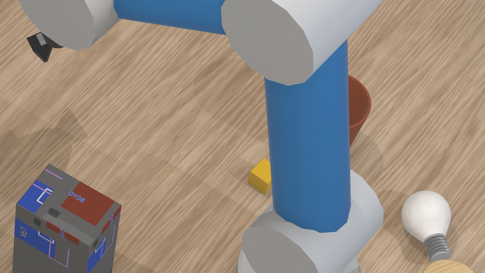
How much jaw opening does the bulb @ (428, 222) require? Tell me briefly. Roughly 0.05m.
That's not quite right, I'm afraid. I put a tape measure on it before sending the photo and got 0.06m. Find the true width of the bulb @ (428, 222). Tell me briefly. Using the given value, 0.06m.
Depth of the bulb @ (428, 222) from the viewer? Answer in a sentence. It's 2.34m away.
